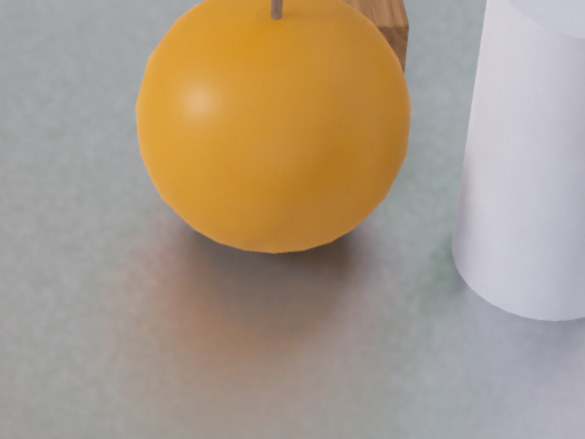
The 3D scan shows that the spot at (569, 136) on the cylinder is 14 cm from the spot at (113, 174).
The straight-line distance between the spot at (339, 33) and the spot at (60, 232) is 10 cm.
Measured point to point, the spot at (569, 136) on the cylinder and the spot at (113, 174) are 14 cm apart.
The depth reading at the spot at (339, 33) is 38 cm.
